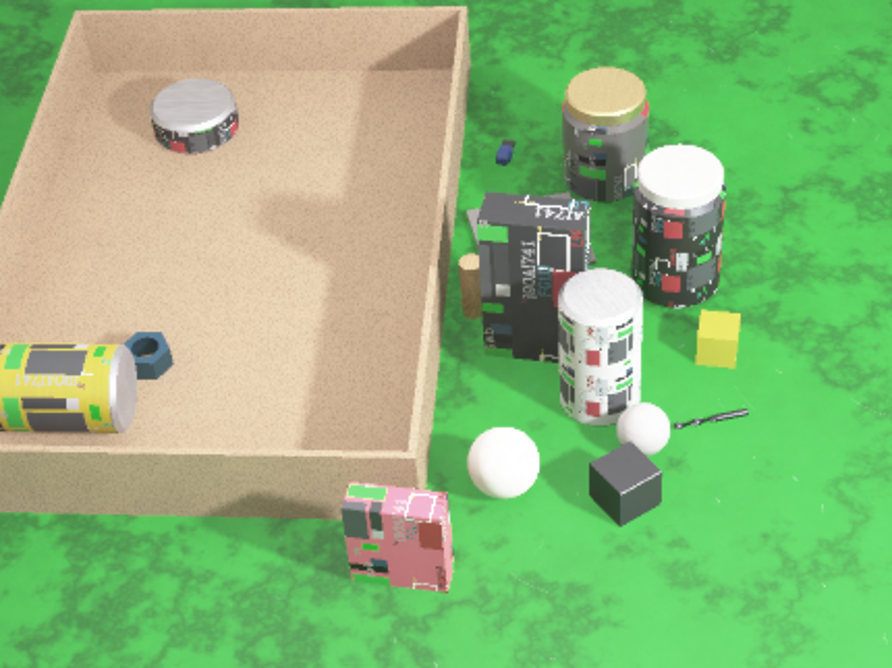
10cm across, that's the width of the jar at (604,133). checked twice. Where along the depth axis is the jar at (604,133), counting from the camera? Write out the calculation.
Physical span ≈ 10.0 cm, as given
Endpoints: (563, 134), (648, 134)
Span in pixels = 648 - 563 = 85 px
Focal length ≈ 1800 px
Distance = focal length × physical span / span in pixels = 1800 × 10.0 / 85 = 211.8 cm
